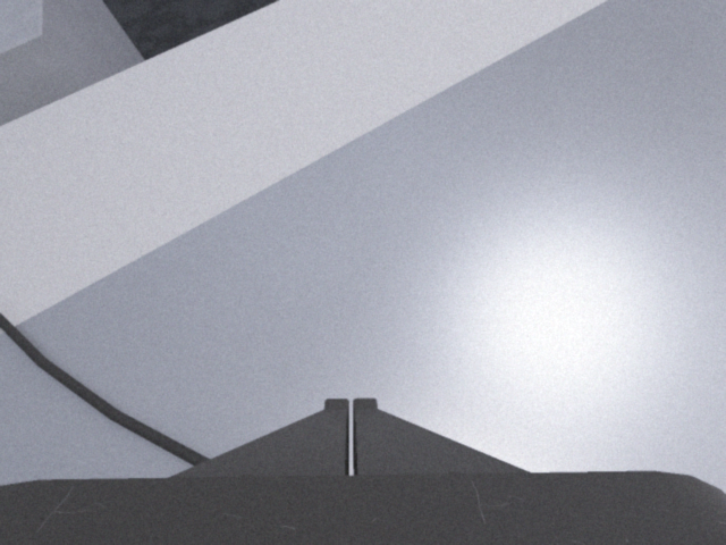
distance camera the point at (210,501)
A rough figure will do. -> Approx. 0.07 metres
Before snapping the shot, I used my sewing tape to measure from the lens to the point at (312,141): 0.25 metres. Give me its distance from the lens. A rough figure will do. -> 0.25 metres
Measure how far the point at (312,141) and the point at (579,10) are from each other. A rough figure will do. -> Approx. 0.15 metres
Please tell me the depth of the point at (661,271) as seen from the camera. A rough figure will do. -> Approx. 0.18 metres
